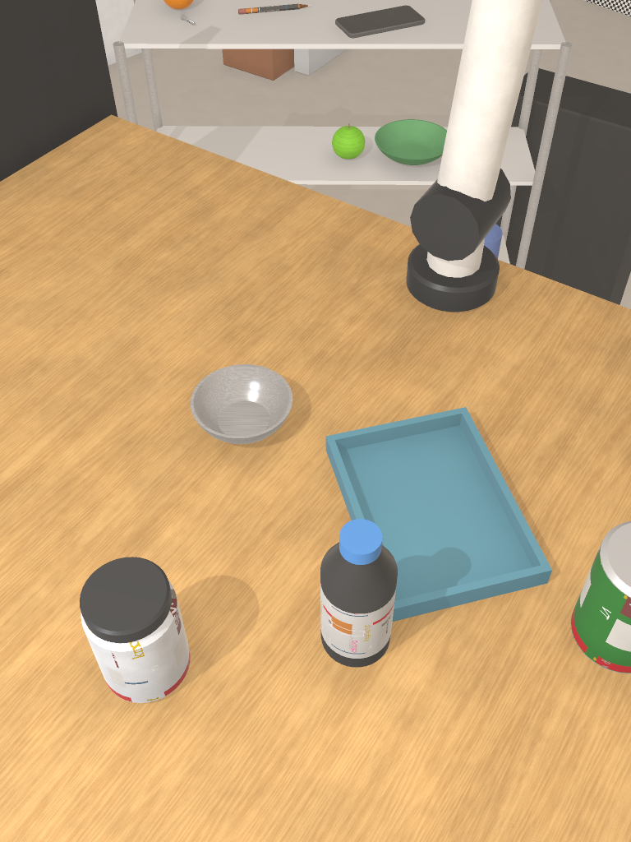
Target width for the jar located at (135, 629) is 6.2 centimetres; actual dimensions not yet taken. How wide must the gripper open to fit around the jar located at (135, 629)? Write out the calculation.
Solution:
Depth: about 61.7 cm
Opposite edges: (88, 641), (182, 618)
Size in pixels = sqrt((182 - 88)^2 + (641 - 618)^2) = 97 px
Focal length: about 860 px
Actual size = depth * size in pixels / focal length = 61.7 * 97 / 860 = 7.0 cm
